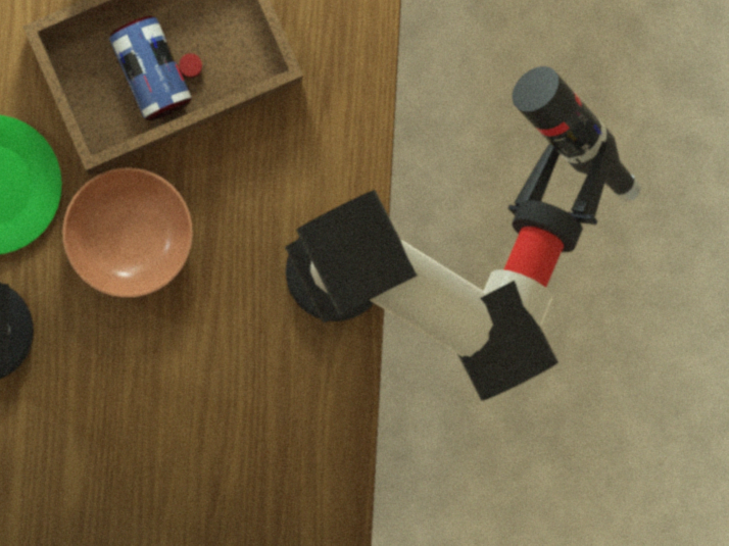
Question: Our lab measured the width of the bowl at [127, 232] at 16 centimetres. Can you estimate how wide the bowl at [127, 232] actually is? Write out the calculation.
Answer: Actual size: about 16.0 cm (given)
So the width is 16.0 cm.
